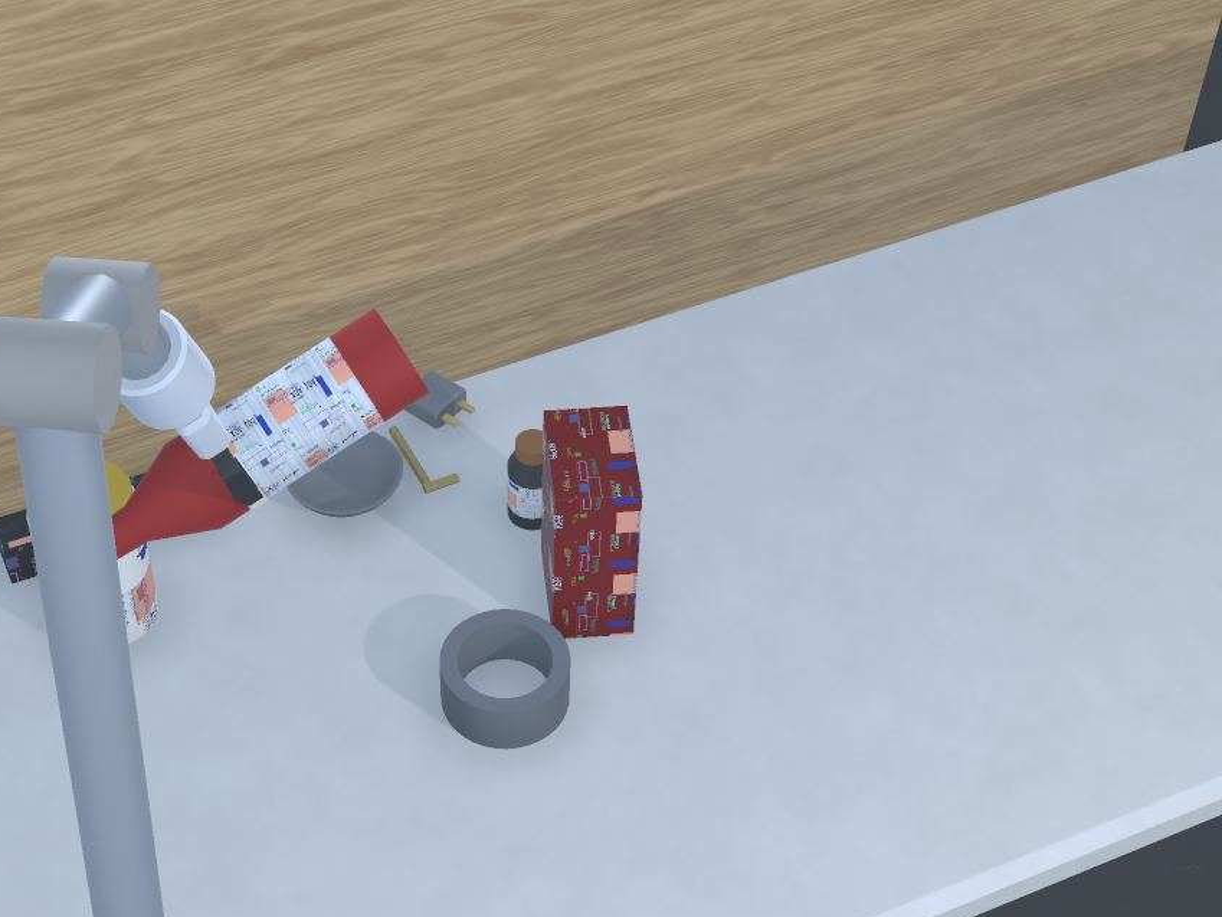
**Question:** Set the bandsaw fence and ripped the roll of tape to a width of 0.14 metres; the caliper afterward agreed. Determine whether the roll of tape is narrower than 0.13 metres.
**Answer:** no

